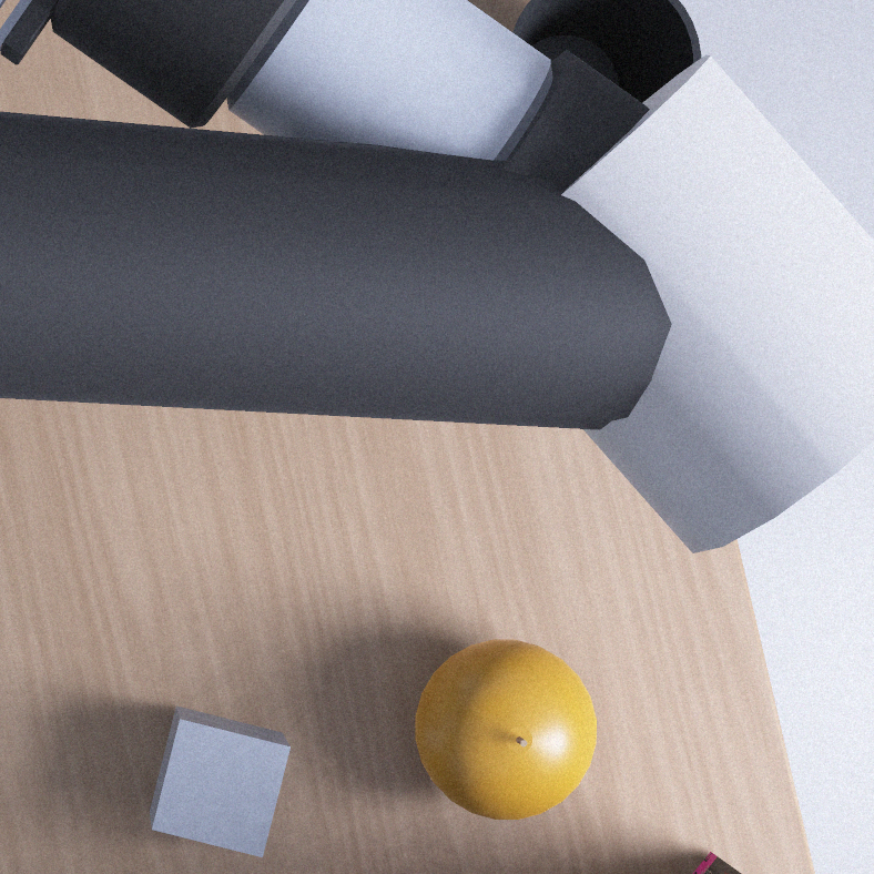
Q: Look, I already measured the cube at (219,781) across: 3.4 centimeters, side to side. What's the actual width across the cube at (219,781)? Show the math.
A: Actual size = 3.4 cm, as given
No estimate is needed, so the answer is 3.4 cm.
